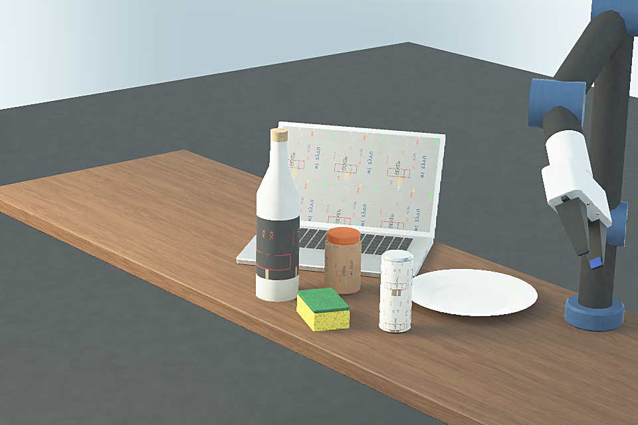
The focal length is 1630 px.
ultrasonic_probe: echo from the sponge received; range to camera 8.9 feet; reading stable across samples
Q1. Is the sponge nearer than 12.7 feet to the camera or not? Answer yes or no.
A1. Yes.

